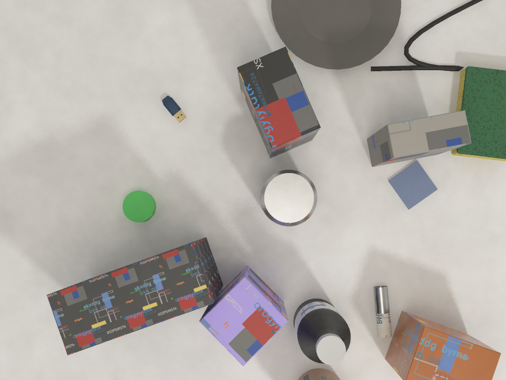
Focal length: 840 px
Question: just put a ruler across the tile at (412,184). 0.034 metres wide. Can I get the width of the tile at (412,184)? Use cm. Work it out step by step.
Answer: Real span ≈ 3.4 cm (your figure)
So the width is 3.4 cm.
